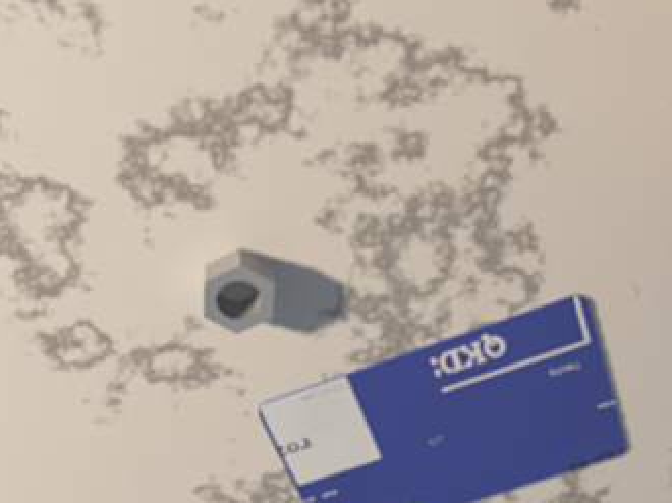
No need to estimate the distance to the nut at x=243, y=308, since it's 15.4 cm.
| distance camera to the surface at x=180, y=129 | 14 cm |
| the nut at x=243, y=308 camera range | 15.4 cm |
